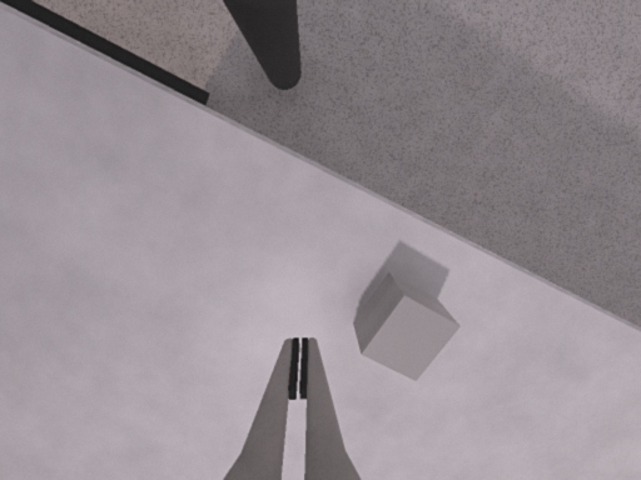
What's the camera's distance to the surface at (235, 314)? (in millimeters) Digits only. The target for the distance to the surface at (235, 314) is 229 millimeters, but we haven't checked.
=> 243
